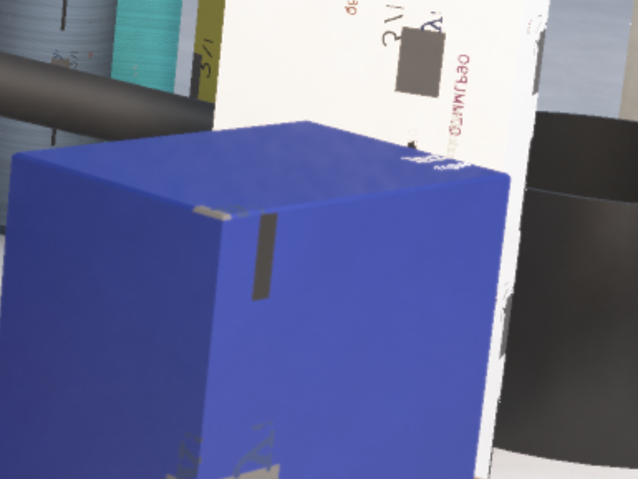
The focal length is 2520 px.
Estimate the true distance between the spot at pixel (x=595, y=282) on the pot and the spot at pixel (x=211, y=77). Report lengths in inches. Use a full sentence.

The Euclidean distance from the spot at pixel (x=595, y=282) on the pot to the spot at pixel (x=211, y=77) measures 11 inches.

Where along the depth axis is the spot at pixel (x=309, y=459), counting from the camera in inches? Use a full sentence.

The distance between the lens and the spot at pixel (x=309, y=459) is 21 inches.

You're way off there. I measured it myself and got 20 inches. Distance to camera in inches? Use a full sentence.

Seen from the camera, the spot at pixel (x=309, y=459) lies at a depth of 20 inches.

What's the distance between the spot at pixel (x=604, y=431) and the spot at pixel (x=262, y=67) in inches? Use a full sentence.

The spot at pixel (x=604, y=431) and the spot at pixel (x=262, y=67) are 8 inches apart.

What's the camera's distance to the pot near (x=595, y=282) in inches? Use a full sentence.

The distance between the lens and the pot near (x=595, y=282) is 33 inches.

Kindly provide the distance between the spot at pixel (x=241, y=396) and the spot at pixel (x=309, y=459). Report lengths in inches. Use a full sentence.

In the real scene, the spot at pixel (x=241, y=396) and the spot at pixel (x=309, y=459) are separated by 1 inch, point to point.

